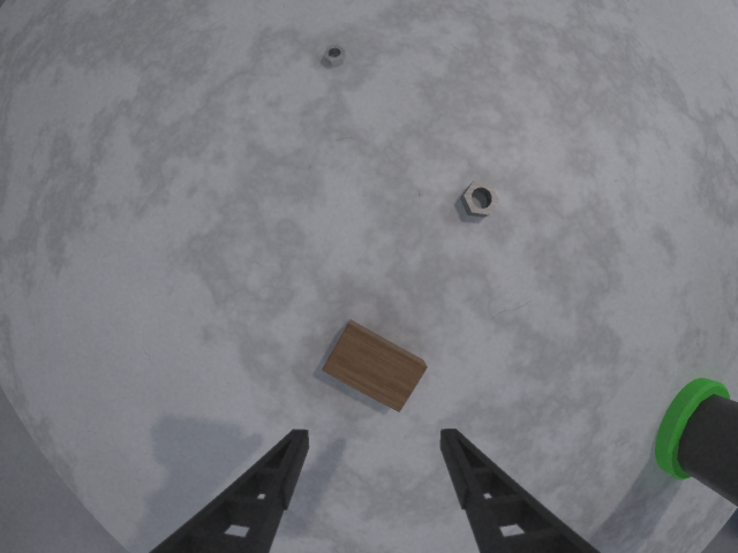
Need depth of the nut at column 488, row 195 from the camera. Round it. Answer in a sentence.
The range from the camera to the nut at column 488, row 195 is 8 inches.

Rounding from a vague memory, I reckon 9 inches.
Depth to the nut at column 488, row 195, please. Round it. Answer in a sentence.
The range from the camera to the nut at column 488, row 195 is 8 inches.

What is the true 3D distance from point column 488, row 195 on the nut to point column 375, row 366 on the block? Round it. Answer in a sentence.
As the crow flies, point column 488, row 195 on the nut to point column 375, row 366 on the block is 5 inches.

